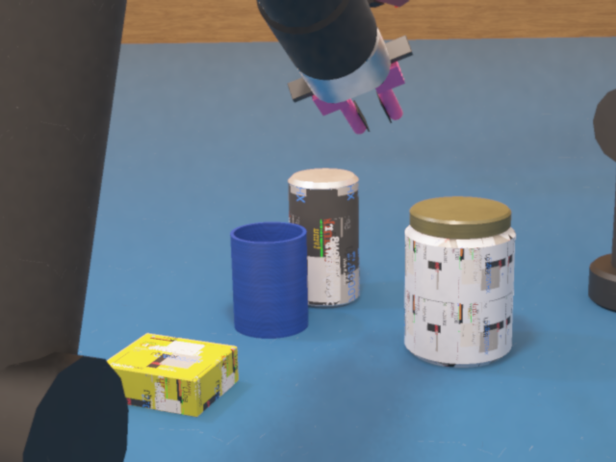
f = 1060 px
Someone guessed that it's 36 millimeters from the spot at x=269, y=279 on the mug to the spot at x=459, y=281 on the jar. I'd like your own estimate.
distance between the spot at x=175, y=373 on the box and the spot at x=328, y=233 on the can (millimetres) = 245
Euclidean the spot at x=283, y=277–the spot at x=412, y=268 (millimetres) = 120
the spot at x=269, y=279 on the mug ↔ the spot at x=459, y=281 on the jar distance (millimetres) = 171
